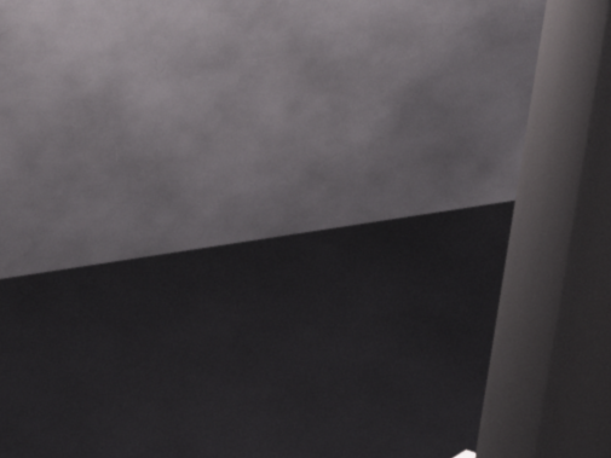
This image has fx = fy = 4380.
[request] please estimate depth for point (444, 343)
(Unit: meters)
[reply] ~2.88 m
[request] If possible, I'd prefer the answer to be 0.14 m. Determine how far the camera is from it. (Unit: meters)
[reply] ~2.88 m
